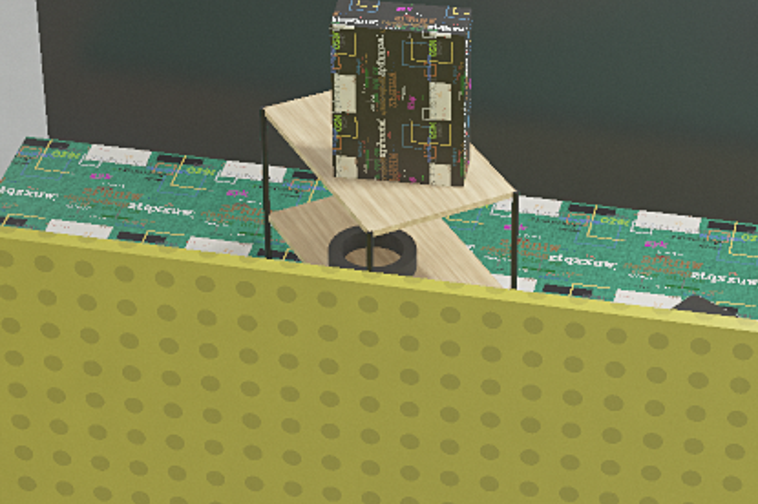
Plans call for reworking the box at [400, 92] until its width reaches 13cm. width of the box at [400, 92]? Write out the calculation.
Depth ≈ 347.8 cm
Opposite edges: (331, 93), (470, 93)
Apparent size = 470 − 331 = 139 px
Focal length ≈ 3060 px
True size = depth × apparent size / focal length = 347.8 × 139 / 3060 = 15.8 cm
